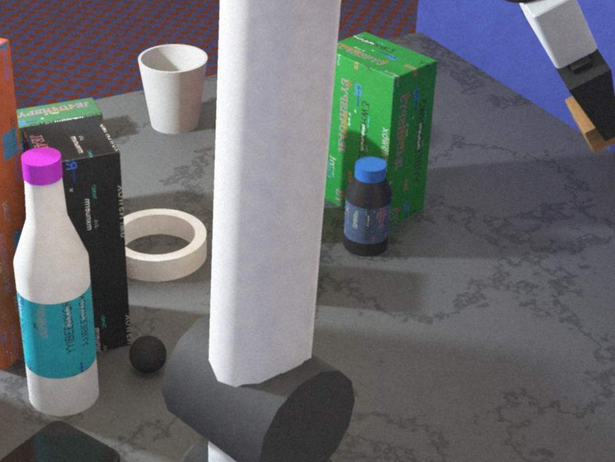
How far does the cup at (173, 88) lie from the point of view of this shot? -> Its depth is about 55.6 in.
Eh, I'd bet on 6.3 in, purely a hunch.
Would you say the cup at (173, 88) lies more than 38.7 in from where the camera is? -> yes
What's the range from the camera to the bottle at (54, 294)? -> 37.8 in or so.
